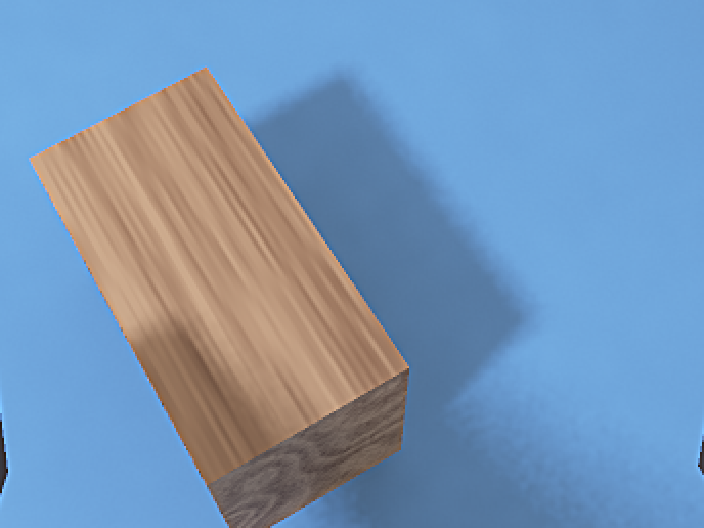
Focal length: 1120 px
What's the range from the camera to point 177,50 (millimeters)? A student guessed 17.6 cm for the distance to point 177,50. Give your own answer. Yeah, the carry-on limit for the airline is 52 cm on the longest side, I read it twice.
236 mm
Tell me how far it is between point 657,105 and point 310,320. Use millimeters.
102 mm
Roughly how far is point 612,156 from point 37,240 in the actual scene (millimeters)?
115 mm
